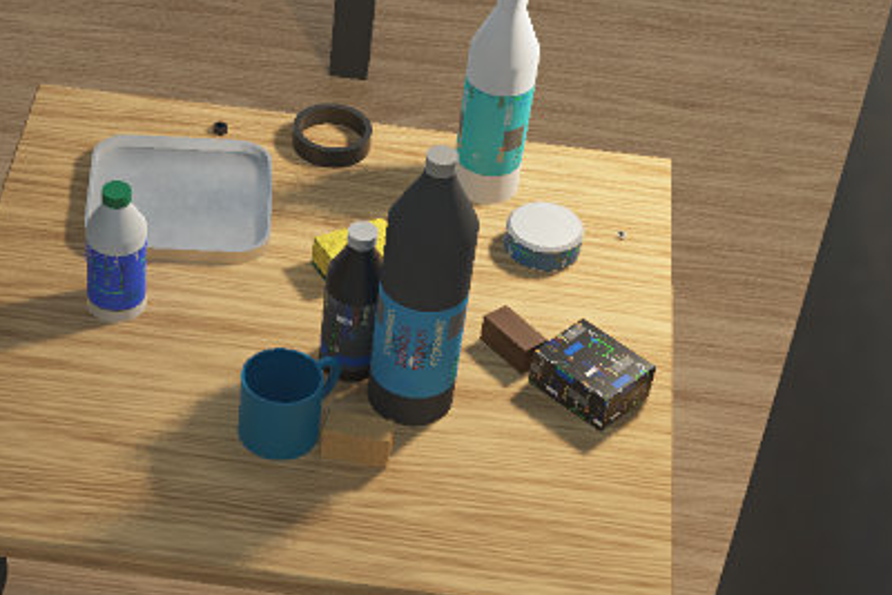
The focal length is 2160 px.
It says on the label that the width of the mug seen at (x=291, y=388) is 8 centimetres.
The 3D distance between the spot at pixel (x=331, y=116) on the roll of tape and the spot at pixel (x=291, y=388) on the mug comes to 49 centimetres.
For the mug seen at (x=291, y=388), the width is 8 centimetres.
